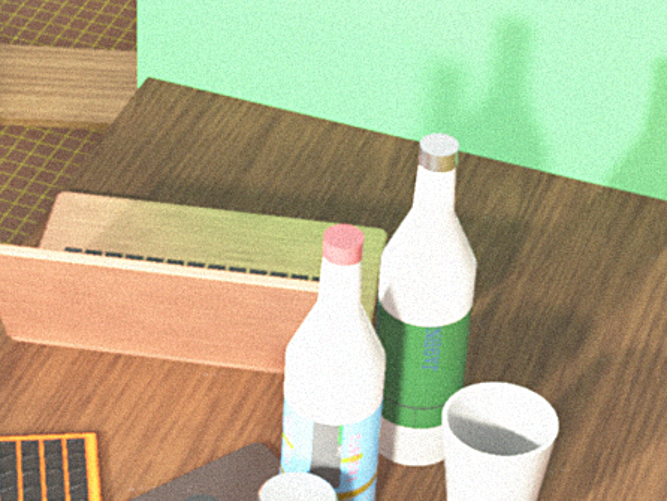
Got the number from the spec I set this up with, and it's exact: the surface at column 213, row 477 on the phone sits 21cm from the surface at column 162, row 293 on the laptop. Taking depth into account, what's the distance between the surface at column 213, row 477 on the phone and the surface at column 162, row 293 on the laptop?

It comes to 21cm.

